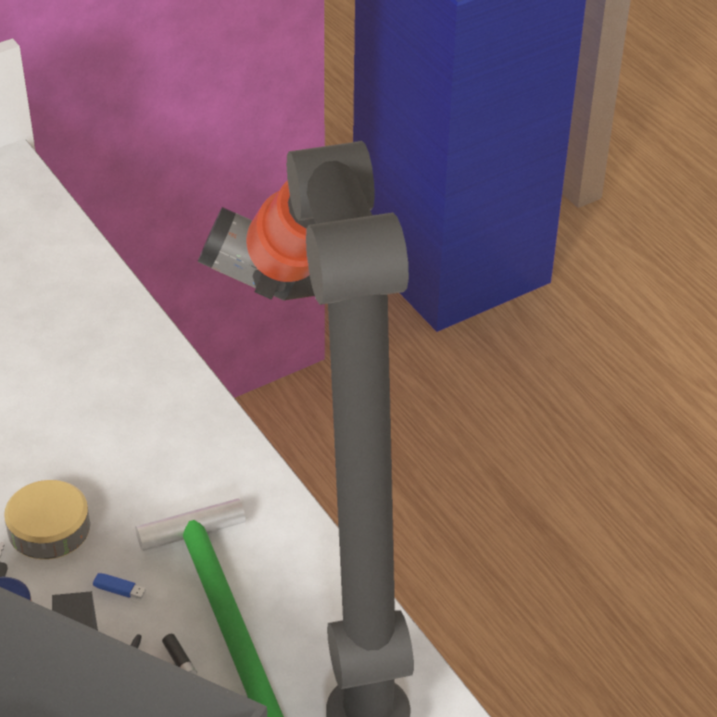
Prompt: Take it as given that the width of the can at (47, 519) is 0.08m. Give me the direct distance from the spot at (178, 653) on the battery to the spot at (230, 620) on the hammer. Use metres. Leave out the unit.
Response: 0.06

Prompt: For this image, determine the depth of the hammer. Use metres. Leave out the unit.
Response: 1.61

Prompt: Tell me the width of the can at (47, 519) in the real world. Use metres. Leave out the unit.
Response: 0.08

